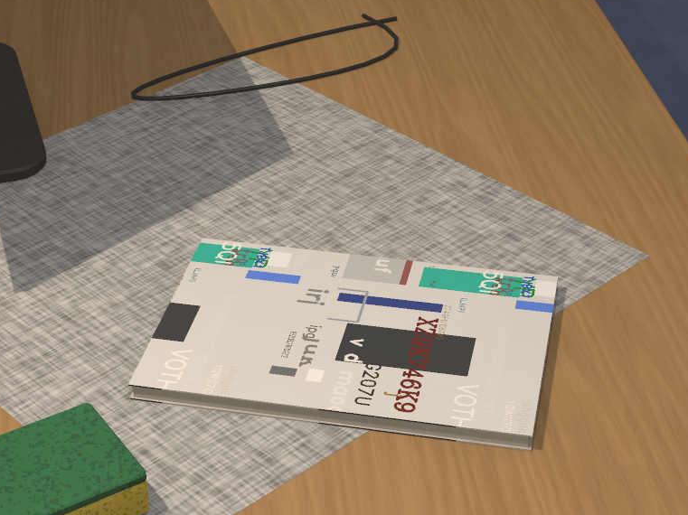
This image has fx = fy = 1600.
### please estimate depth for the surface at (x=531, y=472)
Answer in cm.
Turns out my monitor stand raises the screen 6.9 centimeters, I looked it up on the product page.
88.5 centimeters.

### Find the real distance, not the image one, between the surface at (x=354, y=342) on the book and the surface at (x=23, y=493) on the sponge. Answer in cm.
23.2 centimeters.

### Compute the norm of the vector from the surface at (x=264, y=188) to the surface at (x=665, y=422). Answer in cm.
35.5 centimeters.

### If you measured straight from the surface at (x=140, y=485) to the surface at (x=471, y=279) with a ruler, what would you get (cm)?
28 centimeters.

